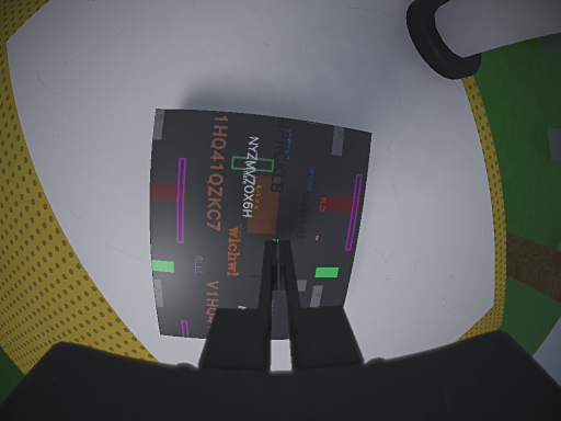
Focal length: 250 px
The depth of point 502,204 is 22.9 centimetres.
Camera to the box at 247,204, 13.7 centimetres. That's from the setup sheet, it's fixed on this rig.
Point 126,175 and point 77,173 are 4.5 centimetres apart.
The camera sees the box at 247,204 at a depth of 13.7 centimetres.
